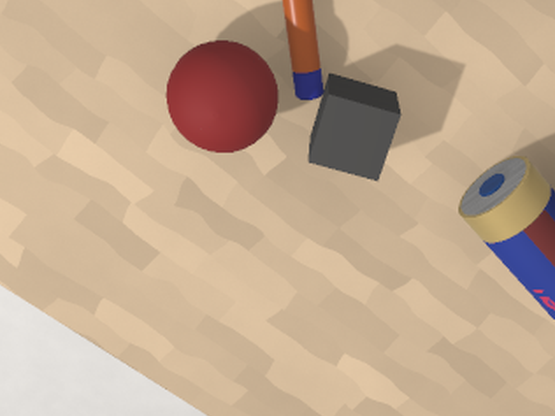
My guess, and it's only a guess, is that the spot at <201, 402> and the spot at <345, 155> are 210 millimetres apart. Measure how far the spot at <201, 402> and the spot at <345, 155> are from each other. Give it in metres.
0.149
